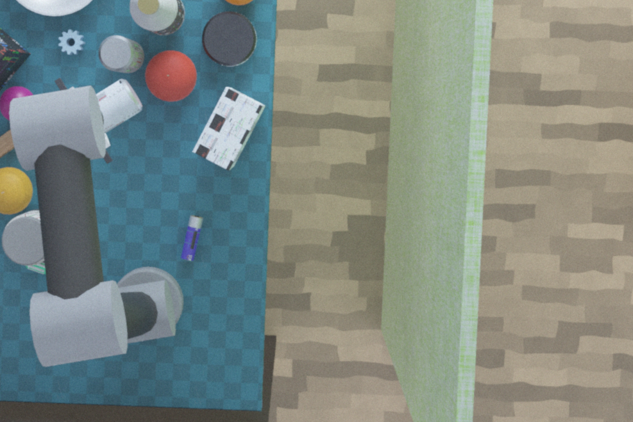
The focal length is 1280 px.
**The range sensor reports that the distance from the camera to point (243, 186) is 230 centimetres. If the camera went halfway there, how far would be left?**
115 centimetres

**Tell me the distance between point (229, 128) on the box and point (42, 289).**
49 centimetres

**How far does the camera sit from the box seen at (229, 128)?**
212 centimetres

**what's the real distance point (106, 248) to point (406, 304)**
63 centimetres

